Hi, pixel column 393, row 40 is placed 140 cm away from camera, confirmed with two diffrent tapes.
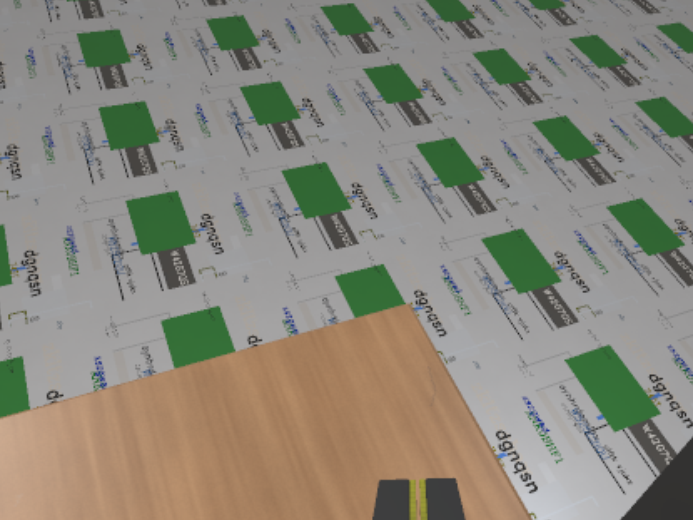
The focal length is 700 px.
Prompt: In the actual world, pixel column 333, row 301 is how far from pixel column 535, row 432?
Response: ~31.2 cm

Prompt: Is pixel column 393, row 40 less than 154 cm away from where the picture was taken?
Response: Yes

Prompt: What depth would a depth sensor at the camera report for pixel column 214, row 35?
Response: ~136.6 cm

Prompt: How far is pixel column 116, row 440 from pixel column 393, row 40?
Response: ~130.9 cm

